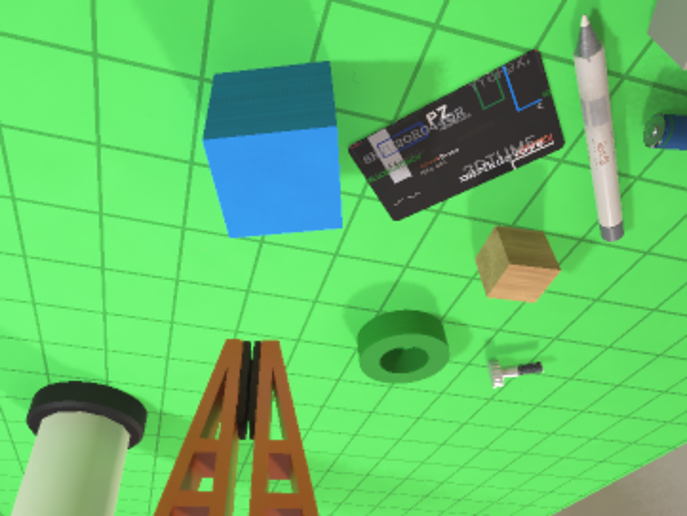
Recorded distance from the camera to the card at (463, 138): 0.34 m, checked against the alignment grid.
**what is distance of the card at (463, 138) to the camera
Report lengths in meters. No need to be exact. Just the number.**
0.34

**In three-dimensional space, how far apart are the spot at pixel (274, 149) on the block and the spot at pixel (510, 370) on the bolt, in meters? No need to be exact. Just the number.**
0.35

